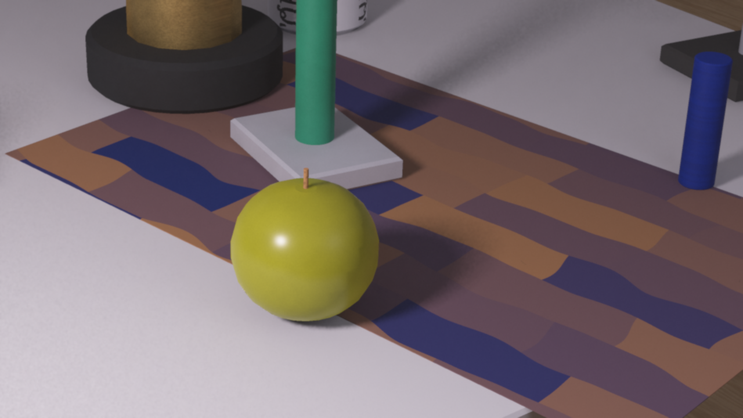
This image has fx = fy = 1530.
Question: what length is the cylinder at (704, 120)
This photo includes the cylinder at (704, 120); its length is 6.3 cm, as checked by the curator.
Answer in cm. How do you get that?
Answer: Physical size = 6.3 cm (from the question)
So the length is 6.3 cm.
